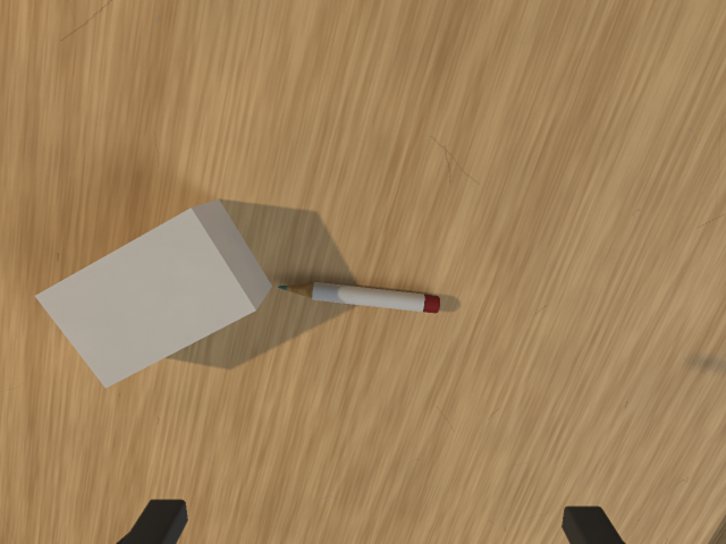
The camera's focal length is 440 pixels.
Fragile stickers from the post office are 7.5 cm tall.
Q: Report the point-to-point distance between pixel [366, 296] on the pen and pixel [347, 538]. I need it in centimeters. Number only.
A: 19
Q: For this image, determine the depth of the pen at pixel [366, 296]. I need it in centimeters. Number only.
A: 26
